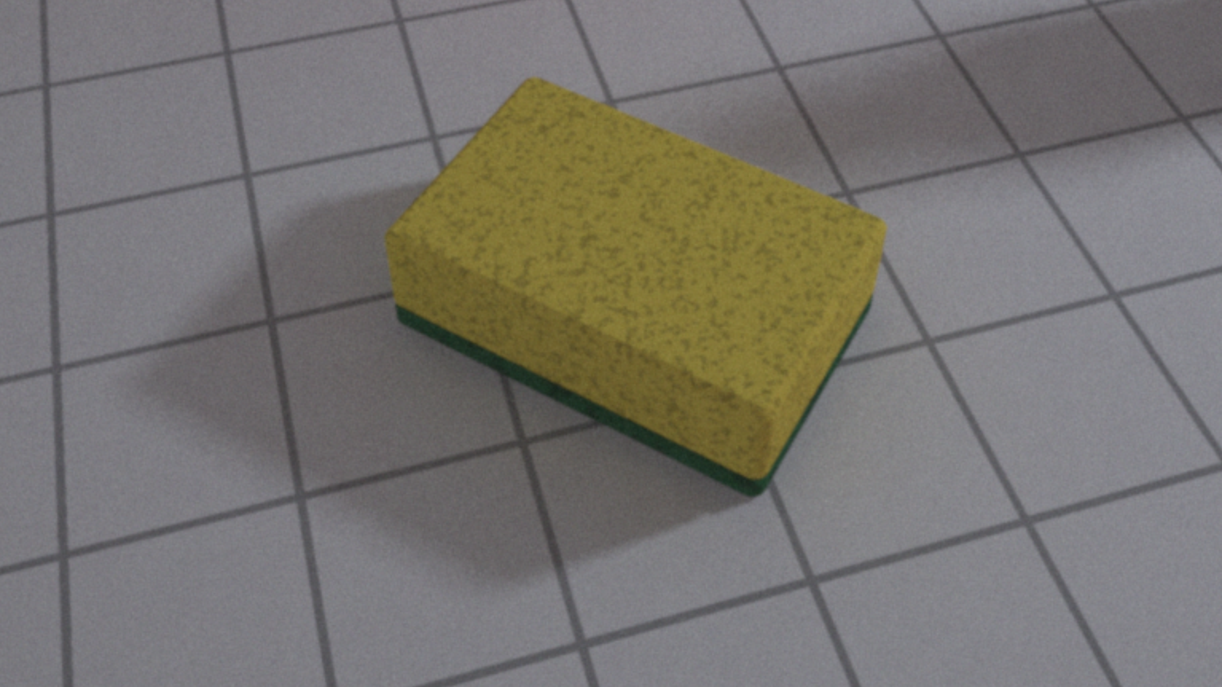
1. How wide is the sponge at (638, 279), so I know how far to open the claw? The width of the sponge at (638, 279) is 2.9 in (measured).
2.9 in
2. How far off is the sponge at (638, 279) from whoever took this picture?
13.7 in
